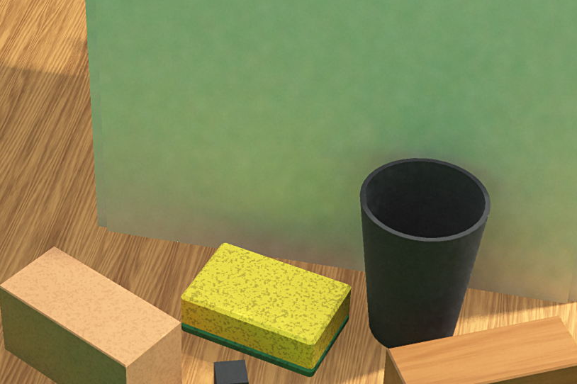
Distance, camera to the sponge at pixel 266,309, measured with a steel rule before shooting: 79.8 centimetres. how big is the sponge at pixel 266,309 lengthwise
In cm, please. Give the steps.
Distance ≈ 79.8 cm (as stated)
Edge pixels: (193, 281), (338, 334)
Size in pixels = √((338 − 193)² + (334 − 281)²) = 154 px
Focal length ≈ 1530 px
True size = distance × size in pixels ÷ focal length = 79.8 × 154 ÷ 1530 = 8.0 cm
